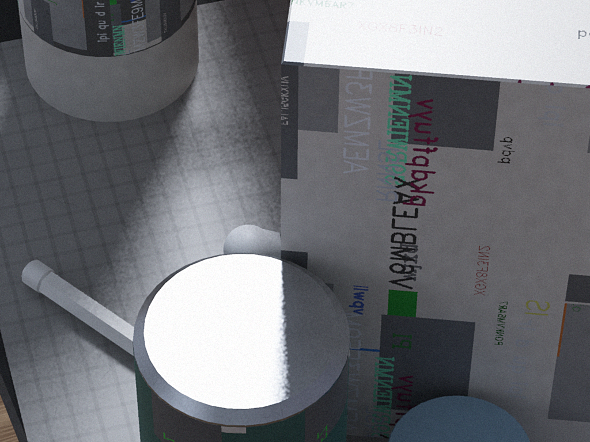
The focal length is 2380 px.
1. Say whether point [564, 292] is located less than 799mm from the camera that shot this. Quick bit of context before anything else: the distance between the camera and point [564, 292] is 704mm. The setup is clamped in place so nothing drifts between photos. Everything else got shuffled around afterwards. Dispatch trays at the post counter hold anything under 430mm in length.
yes
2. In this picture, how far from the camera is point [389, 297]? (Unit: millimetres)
about 715mm
